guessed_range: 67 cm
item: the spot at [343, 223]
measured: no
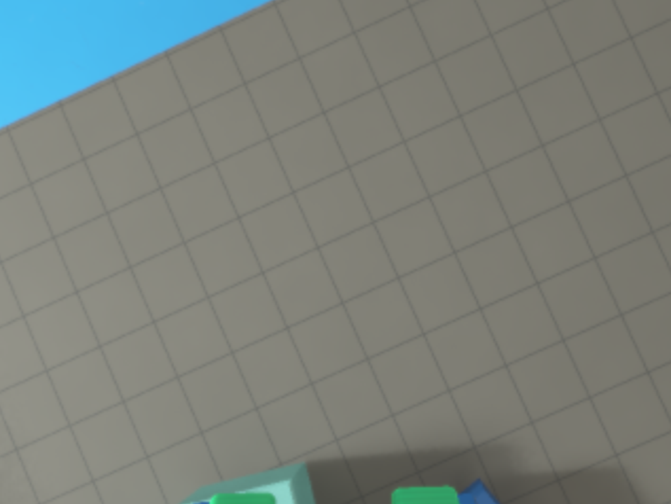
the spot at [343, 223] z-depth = 44 cm
